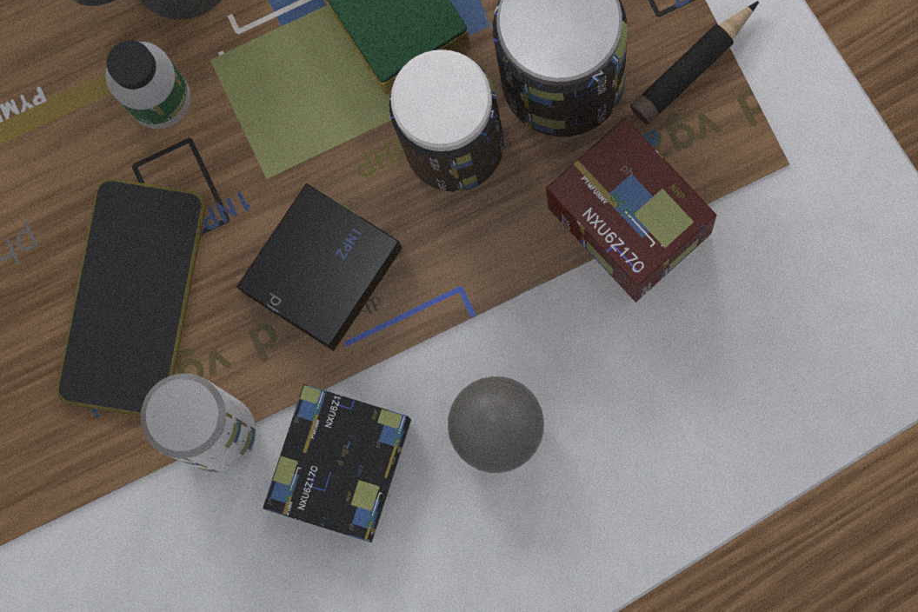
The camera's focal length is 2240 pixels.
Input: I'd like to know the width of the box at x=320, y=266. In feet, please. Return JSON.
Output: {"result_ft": 0.3}
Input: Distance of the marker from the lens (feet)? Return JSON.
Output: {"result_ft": 5.1}
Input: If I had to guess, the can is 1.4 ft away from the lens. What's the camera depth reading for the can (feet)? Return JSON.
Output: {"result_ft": 4.6}
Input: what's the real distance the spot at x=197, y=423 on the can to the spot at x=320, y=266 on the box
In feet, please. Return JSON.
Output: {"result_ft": 0.6}
